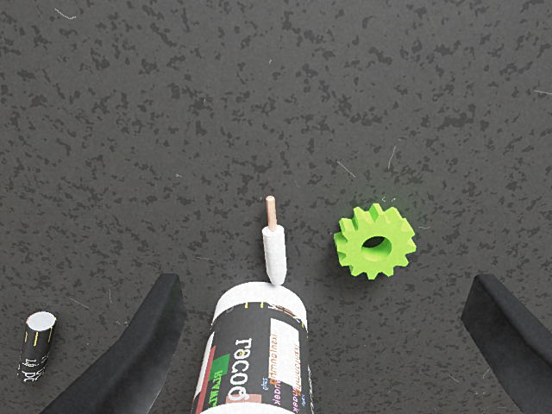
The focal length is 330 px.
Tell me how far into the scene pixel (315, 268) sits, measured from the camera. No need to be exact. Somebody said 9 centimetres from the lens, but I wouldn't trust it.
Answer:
Approximately 18 centimetres.
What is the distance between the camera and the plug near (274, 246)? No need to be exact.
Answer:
16 centimetres from the camera.
